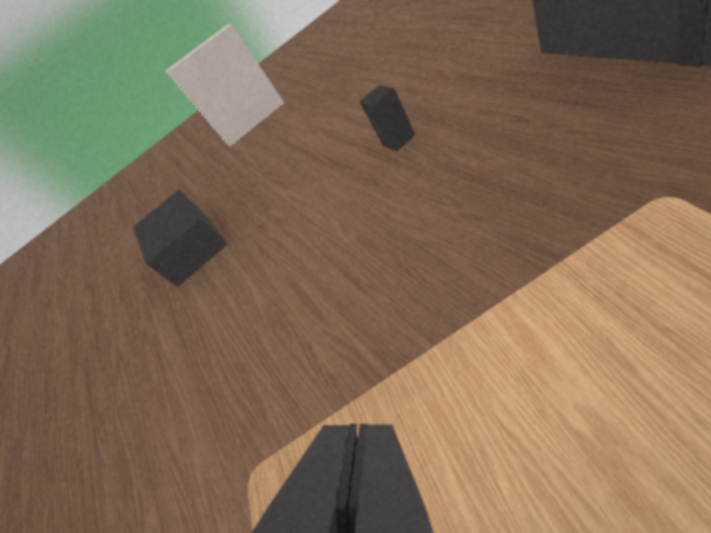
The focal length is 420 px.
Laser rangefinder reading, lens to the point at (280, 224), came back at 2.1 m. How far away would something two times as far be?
That comes to 4.2 m.
